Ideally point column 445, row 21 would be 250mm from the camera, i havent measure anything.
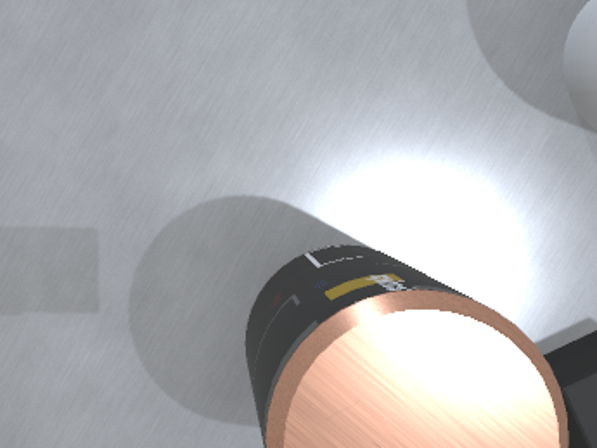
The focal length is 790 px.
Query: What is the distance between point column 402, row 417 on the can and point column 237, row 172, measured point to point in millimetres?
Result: Roughly 129mm.
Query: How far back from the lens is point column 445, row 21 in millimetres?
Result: 300mm.
